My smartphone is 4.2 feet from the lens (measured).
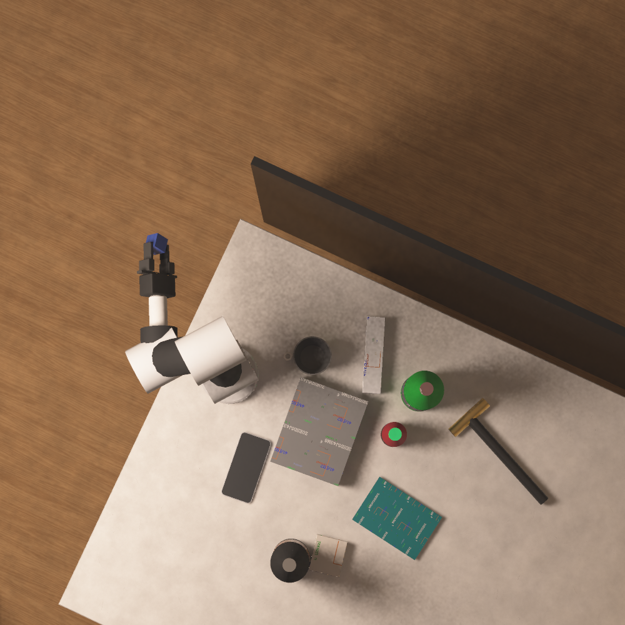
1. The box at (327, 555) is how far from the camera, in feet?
14.8 feet
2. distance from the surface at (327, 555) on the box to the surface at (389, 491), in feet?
0.7 feet
